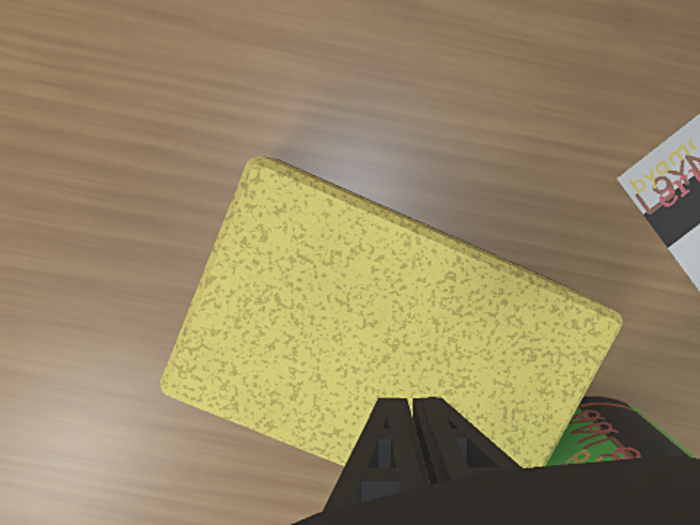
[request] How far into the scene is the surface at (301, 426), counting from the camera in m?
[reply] Roughly 0.14 m from the viewpoint.
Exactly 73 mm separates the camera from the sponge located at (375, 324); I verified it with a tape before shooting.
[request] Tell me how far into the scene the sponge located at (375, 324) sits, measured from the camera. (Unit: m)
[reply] 0.073 m from the camera.
